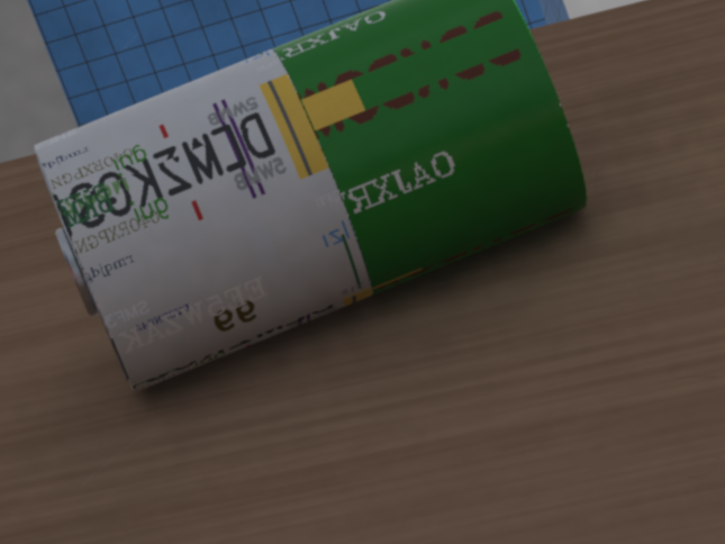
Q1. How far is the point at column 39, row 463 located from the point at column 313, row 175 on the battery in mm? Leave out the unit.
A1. 49

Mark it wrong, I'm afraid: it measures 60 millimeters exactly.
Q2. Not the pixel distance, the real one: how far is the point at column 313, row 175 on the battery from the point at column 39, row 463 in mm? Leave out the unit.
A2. 60

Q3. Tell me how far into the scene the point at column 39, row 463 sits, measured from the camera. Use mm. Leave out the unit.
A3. 546

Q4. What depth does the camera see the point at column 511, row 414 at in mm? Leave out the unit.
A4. 505

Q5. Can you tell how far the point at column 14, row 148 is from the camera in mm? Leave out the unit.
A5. 4201

